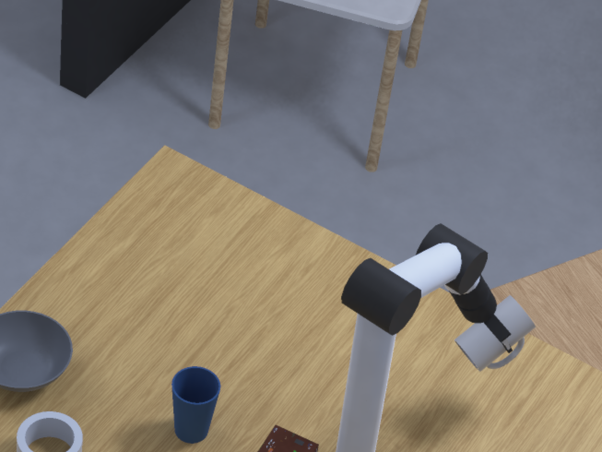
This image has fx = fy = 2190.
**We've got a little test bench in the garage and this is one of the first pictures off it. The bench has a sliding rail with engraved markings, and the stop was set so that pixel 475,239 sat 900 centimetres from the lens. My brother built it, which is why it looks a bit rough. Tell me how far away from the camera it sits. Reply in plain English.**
It's 900 centimetres.

